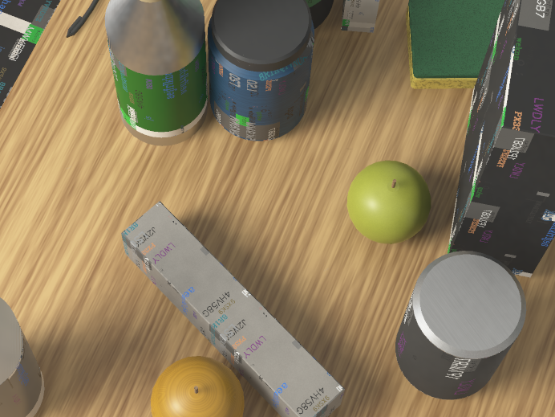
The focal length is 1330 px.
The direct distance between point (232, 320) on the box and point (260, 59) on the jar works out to 0.182m.
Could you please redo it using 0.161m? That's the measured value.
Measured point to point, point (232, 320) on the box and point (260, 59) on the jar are 0.161m apart.
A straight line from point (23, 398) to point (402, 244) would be 0.267m long.
